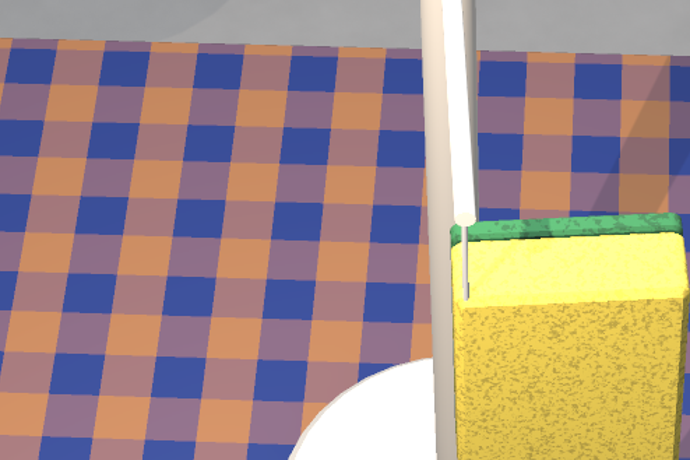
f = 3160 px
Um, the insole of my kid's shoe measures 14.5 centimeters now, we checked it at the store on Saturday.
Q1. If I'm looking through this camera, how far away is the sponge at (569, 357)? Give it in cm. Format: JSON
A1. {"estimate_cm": 83.6}

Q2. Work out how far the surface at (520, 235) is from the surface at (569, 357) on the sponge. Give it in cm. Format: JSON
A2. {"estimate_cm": 3.5}

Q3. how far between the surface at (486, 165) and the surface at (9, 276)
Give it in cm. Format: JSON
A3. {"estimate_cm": 18.5}

